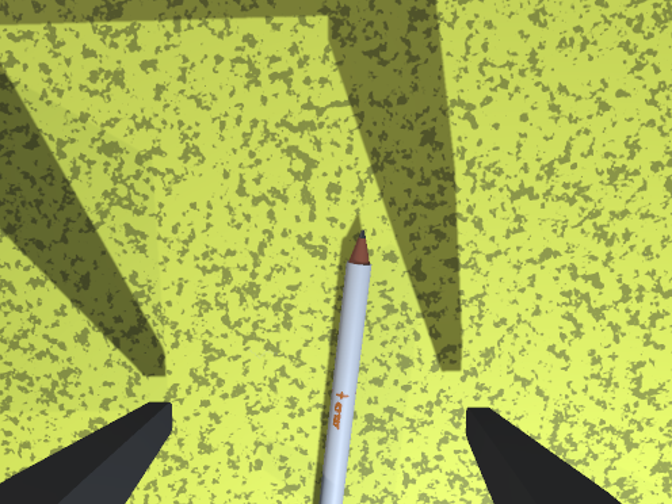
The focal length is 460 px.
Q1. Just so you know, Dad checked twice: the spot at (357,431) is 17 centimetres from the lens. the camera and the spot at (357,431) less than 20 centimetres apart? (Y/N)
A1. Y

